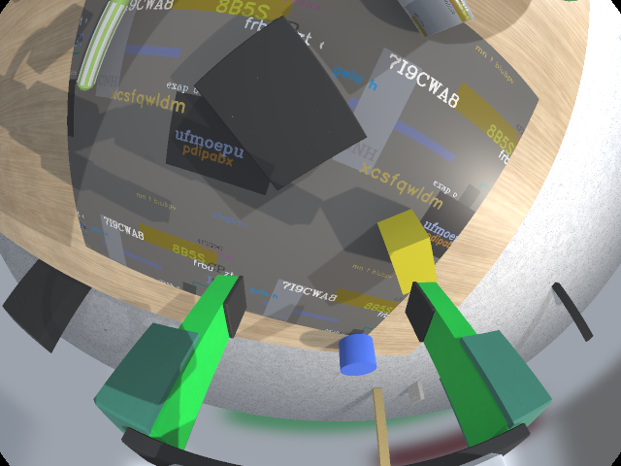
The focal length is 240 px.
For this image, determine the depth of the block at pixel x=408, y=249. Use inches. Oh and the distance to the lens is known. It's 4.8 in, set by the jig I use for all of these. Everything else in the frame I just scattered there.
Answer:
4.8 in
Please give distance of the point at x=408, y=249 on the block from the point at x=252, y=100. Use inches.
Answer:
4.3 in
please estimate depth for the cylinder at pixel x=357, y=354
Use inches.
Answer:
8.1 in
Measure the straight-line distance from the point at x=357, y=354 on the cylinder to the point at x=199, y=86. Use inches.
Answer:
9.5 in
